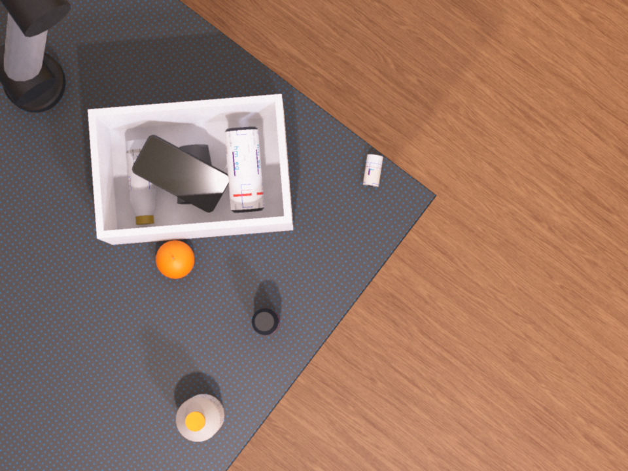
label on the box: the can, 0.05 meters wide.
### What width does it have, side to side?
0.05 meters.

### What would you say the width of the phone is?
0.07 meters.

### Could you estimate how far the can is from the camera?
2.23 meters.

